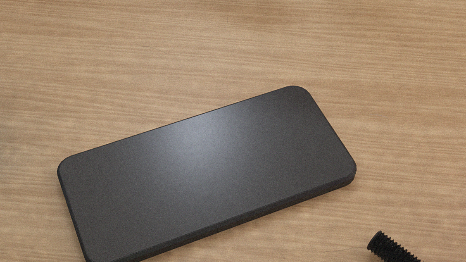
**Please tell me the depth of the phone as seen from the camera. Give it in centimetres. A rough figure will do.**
34 centimetres

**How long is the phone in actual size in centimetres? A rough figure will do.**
15 centimetres

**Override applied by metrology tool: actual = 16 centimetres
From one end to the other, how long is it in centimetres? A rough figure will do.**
16 centimetres

